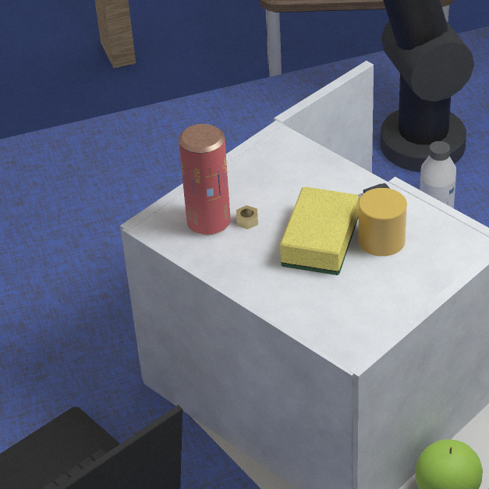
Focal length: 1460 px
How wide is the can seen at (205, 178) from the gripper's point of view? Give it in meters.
My estimate is 0.05 metres.
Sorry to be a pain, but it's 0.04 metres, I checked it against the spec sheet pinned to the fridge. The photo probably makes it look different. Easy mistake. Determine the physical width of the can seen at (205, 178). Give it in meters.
That's given as 0.04 metres.
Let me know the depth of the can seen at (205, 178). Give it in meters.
It's 1.29 metres away.
